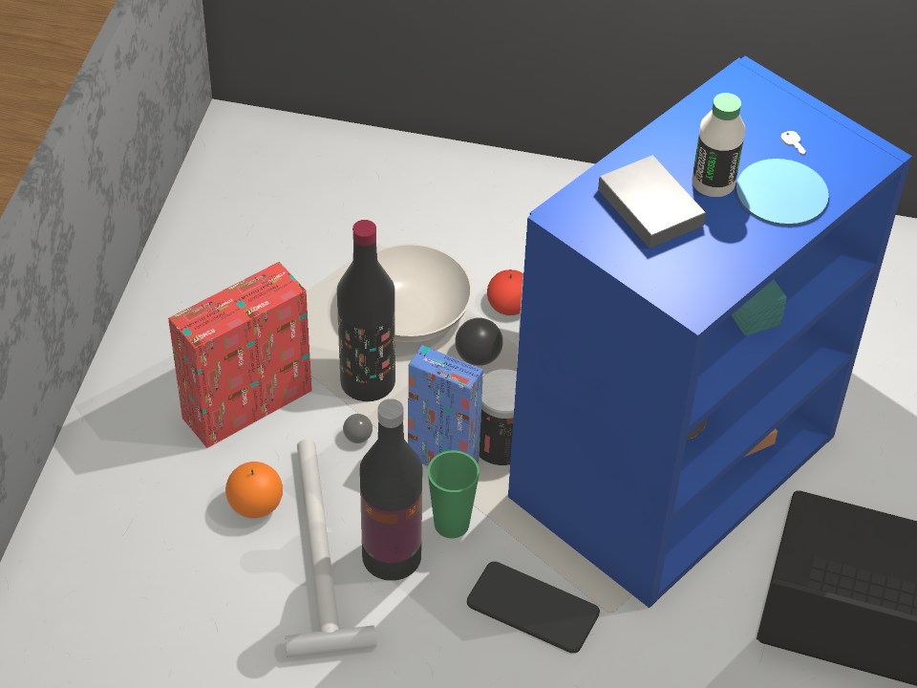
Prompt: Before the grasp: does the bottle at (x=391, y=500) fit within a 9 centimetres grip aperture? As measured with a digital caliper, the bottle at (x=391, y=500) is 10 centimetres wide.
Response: nope

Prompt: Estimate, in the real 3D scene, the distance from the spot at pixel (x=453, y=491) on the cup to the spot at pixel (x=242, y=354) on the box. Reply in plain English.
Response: A straight line from the spot at pixel (x=453, y=491) on the cup to the spot at pixel (x=242, y=354) on the box would be 45 centimetres long.

